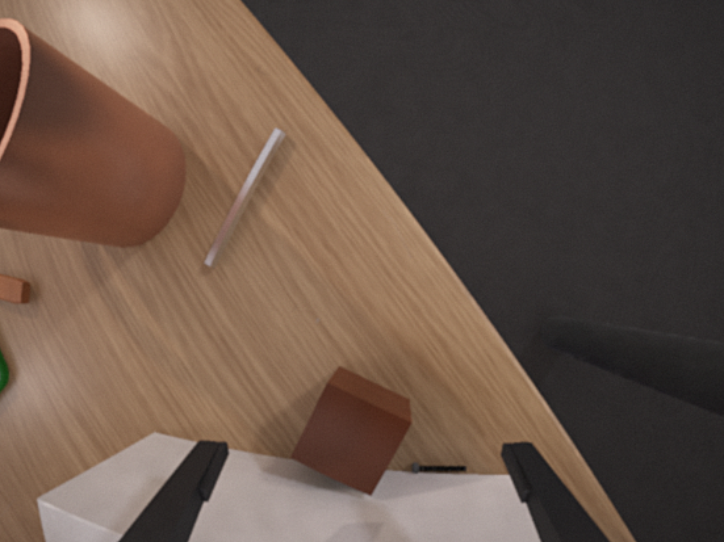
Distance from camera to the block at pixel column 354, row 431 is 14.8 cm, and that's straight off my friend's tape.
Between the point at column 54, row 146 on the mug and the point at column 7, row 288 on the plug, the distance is 14.7 cm.
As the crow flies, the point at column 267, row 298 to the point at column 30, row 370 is 15.6 cm.
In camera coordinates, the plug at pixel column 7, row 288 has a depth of 19.1 cm.
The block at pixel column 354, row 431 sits 14.8 cm from the camera.
